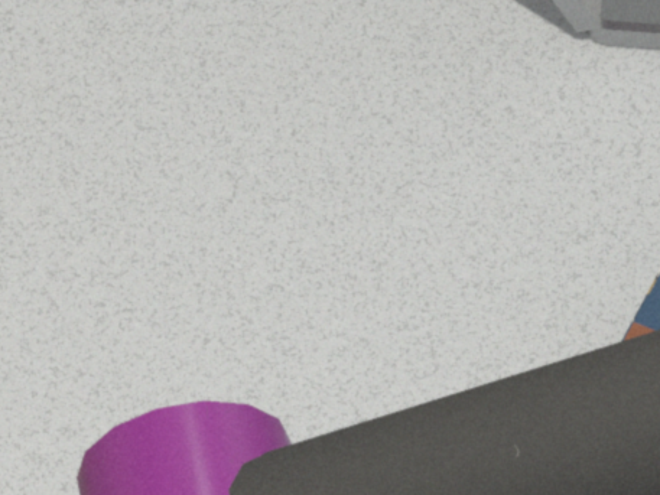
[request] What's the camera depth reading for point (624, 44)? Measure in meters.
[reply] 2.08
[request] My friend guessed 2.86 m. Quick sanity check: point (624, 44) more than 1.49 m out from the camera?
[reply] Yes
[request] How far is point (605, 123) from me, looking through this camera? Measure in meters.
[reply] 2.07
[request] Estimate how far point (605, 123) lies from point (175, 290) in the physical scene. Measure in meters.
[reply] 0.14
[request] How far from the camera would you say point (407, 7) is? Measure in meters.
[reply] 2.1
